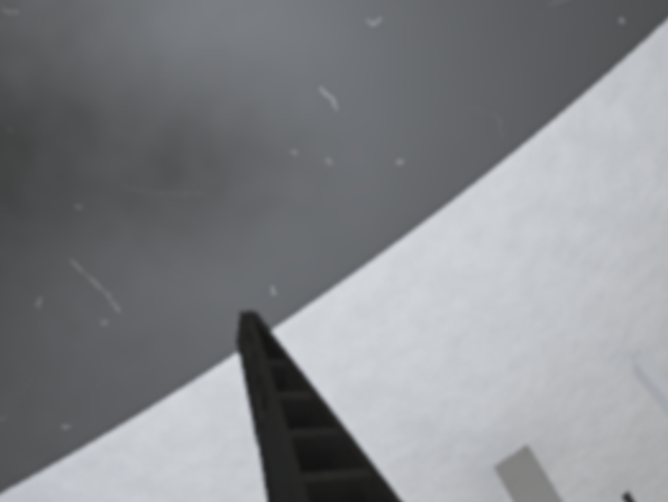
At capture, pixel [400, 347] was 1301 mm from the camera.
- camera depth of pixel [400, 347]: 1301 mm.
